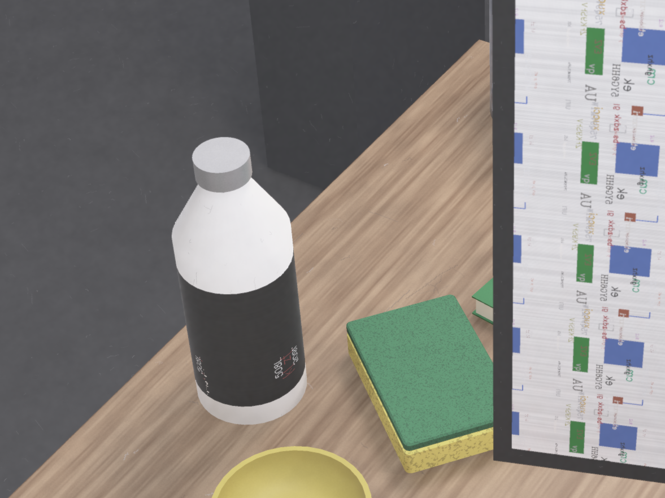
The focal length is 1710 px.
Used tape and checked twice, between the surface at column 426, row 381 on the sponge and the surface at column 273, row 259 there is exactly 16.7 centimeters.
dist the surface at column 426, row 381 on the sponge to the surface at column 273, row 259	16.7 centimeters
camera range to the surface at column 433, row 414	130.3 centimeters
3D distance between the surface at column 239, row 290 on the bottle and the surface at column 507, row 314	27.4 centimeters
